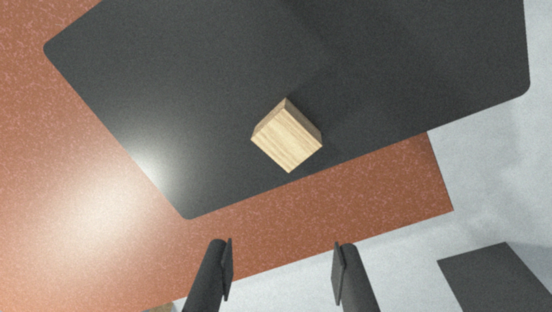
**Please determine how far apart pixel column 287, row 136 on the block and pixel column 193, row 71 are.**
The segment joining pixel column 287, row 136 on the block and pixel column 193, row 71 has a length of 14.7 centimeters.

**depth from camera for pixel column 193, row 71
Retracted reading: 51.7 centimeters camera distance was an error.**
Pixel column 193, row 71 is at a depth of 34.5 centimeters.

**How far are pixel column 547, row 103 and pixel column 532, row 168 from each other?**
Measured in 3D, the distance from pixel column 547, row 103 to pixel column 532, row 168 is 32.9 centimeters.

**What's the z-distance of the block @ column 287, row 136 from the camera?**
The camera sees the block @ column 287, row 136 at a depth of 33 centimeters.

